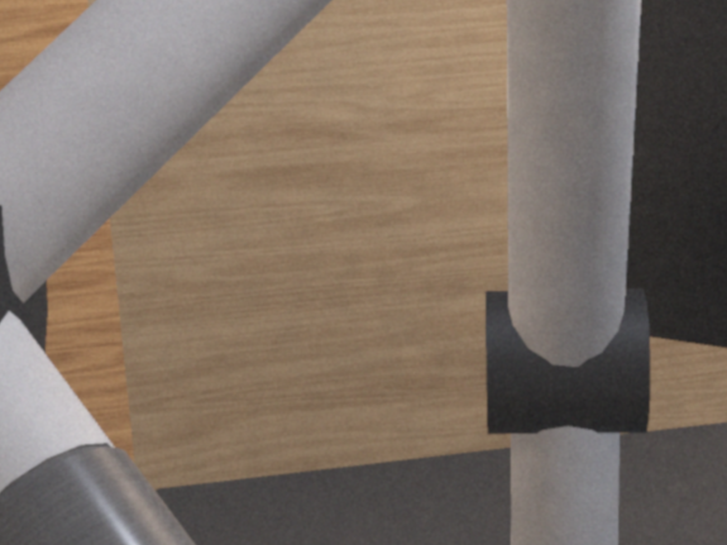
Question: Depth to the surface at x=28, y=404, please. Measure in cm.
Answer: approximately 41cm

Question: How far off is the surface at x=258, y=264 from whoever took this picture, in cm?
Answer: approximately 94.6cm

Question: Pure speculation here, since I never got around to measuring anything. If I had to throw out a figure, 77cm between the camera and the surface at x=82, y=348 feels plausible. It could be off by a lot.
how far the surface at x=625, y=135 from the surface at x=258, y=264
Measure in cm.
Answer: approximately 39.4cm

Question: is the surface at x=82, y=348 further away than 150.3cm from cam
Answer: yes

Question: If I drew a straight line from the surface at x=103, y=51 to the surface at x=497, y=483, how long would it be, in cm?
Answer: approximately 51.6cm

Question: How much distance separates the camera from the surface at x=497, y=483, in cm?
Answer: approximately 90.3cm

